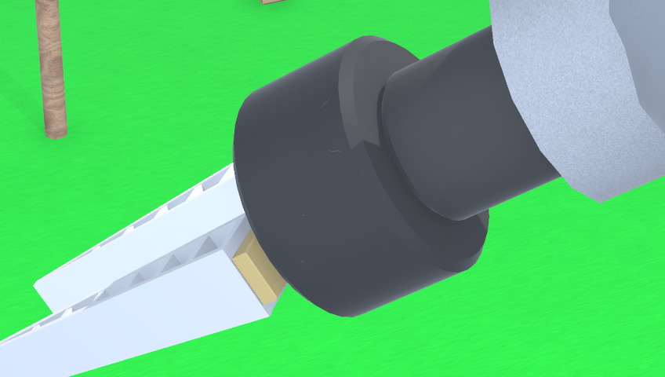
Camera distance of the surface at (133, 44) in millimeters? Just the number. 2592
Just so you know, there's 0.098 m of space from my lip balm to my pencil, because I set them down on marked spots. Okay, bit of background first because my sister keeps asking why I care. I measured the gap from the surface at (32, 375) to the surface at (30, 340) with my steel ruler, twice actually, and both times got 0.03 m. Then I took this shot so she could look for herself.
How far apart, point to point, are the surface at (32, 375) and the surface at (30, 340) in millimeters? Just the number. 30
